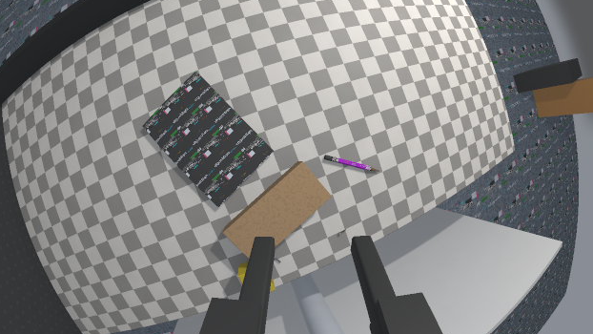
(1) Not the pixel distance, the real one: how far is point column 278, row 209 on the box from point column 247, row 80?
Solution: 26.3 centimetres.
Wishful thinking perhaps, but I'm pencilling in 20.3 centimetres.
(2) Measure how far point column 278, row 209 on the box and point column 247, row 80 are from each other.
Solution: 26.3 centimetres.
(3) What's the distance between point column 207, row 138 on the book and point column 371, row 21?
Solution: 47.2 centimetres.
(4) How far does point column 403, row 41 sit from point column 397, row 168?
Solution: 32.7 centimetres.
